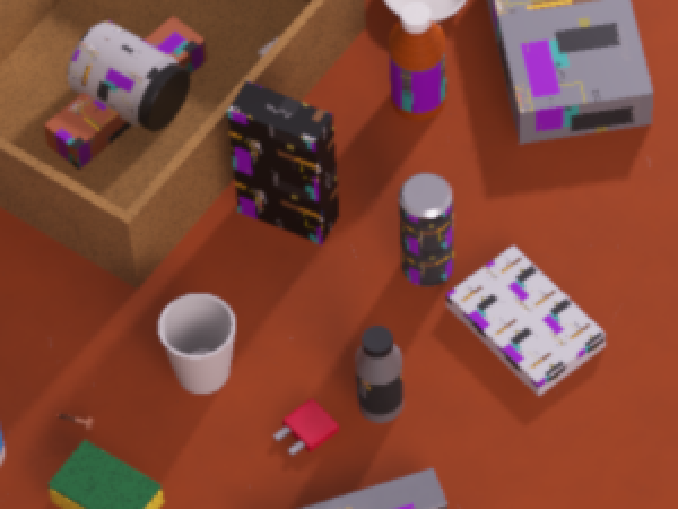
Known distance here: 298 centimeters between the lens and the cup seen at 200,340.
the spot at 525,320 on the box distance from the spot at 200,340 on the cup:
26 centimeters
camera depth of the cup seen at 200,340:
298 centimeters
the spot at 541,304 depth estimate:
298 centimeters
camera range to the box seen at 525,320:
297 centimeters
